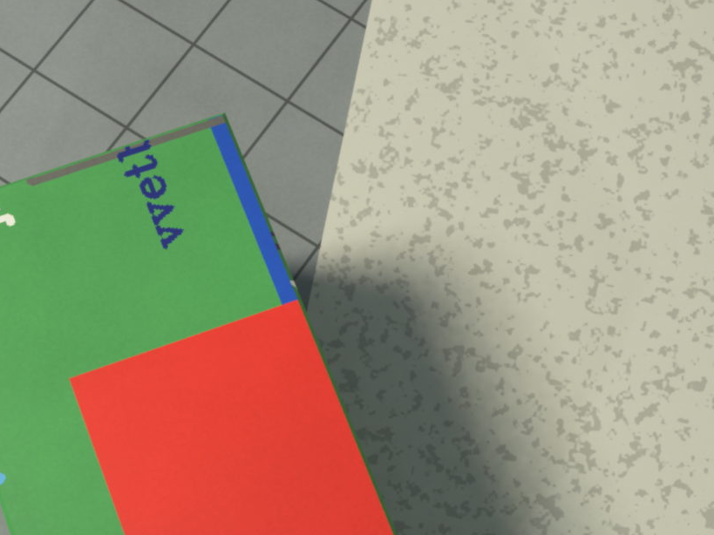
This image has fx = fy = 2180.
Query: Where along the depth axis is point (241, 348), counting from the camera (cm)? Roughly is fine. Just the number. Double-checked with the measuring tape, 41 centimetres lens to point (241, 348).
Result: 41
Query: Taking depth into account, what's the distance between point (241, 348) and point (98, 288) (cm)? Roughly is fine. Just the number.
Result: 3
